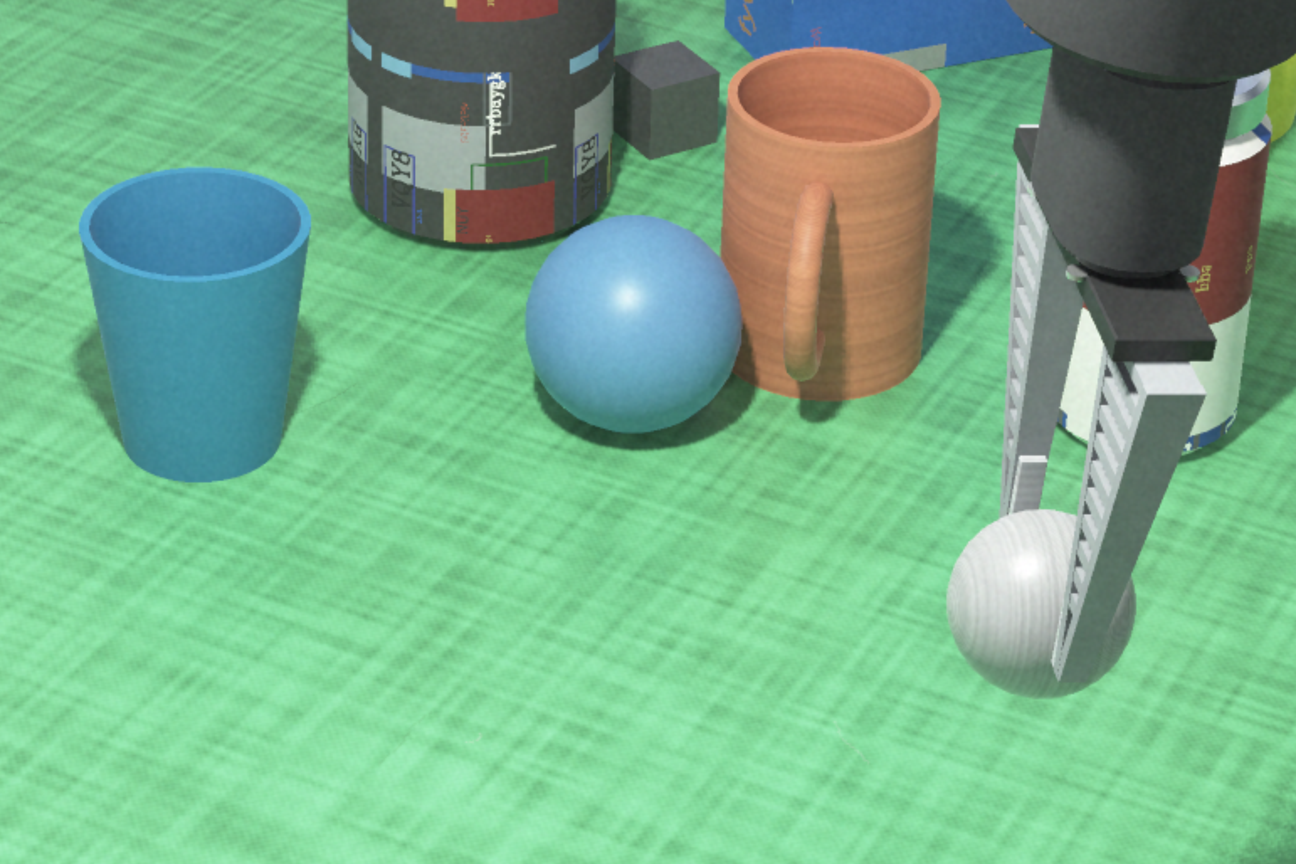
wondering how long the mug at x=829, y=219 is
The longest visible dimension of the mug at x=829, y=219 is 112 mm.
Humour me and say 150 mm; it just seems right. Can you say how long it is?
The true length of the mug at x=829, y=219, not its pixel size, is 112 mm.
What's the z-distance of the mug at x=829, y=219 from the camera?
The range from the camera to the mug at x=829, y=219 is 1170 mm.
